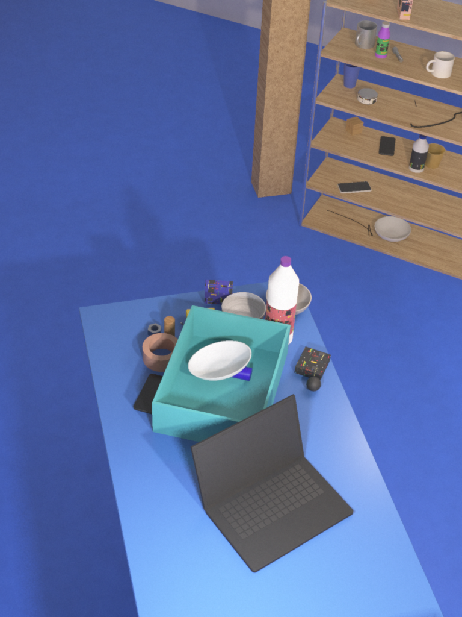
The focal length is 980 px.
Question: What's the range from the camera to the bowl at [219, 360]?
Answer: Approx. 2.87 m

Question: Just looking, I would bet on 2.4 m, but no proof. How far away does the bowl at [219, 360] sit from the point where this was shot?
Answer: Approx. 2.87 m

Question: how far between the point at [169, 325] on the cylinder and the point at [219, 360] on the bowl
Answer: Approx. 0.19 m

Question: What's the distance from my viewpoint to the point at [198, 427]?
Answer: Approx. 2.65 m

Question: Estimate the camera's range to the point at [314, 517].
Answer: Approx. 2.51 m

